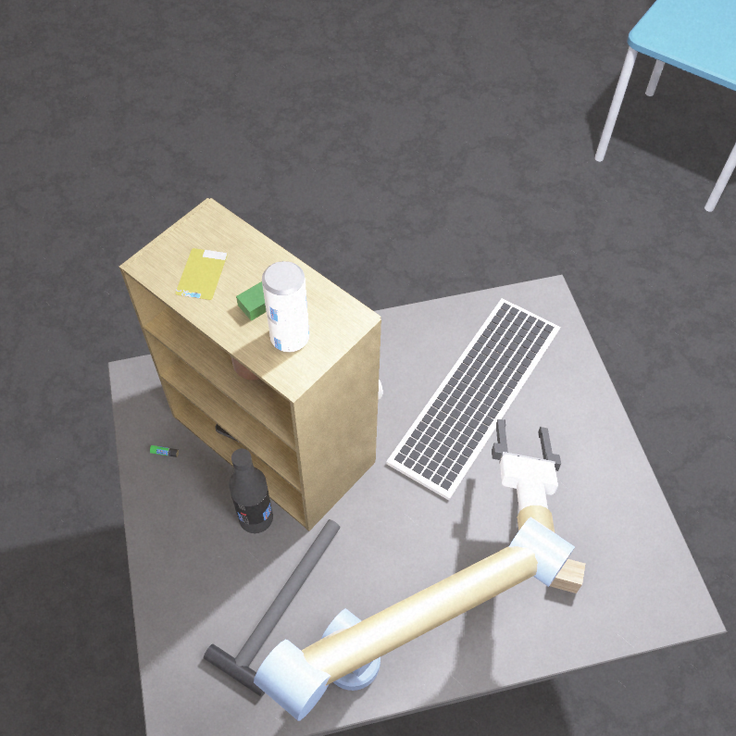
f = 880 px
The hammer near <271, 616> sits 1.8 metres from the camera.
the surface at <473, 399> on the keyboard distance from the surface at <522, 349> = 0.193 metres
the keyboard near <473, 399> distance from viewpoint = 2.095 metres
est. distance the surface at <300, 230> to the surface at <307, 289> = 1.93 metres
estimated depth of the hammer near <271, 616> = 1.8 metres
